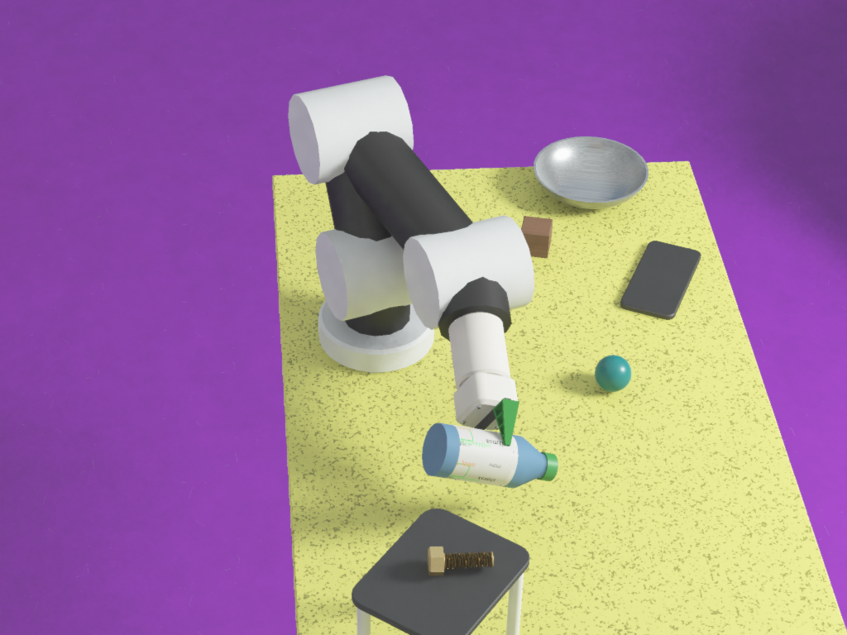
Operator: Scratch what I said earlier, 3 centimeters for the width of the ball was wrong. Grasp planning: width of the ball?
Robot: 4 centimeters
